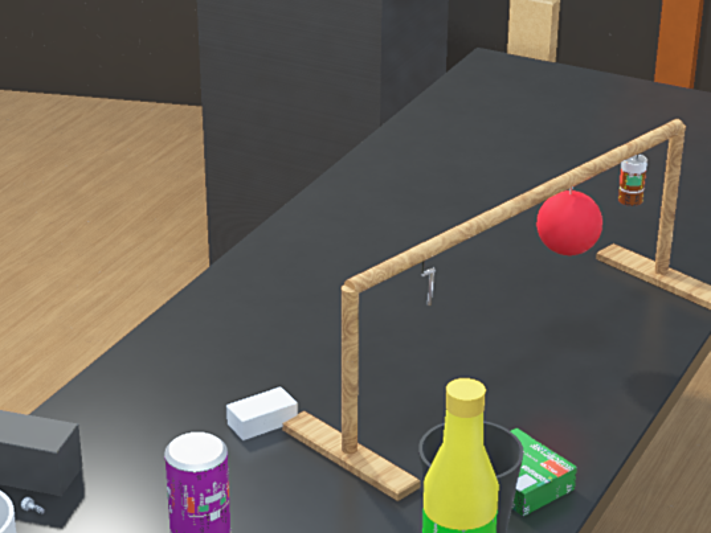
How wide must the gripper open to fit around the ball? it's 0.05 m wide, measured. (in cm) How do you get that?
Real size ≈ 5.0 cm, as given
Answer: 5.0 cm
